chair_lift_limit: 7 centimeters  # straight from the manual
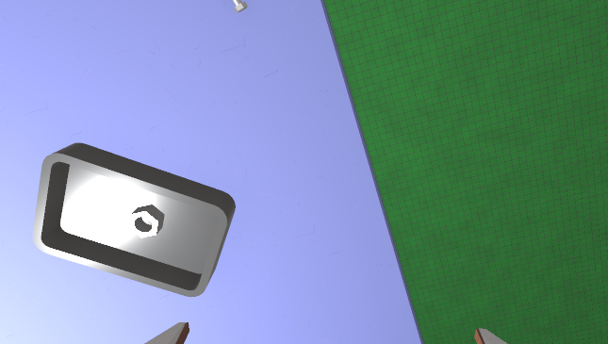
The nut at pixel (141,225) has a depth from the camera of 38 centimeters.
